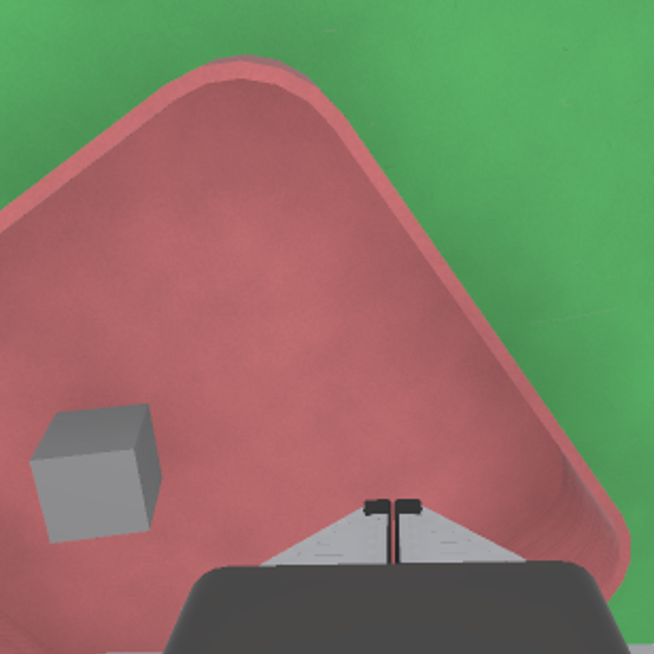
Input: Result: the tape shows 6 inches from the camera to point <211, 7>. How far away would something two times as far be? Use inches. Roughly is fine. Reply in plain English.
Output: That comes to 12 inches.
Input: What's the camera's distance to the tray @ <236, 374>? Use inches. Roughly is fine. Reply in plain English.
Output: That's 7 inches.
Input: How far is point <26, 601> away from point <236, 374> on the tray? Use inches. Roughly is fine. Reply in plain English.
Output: 3 inches
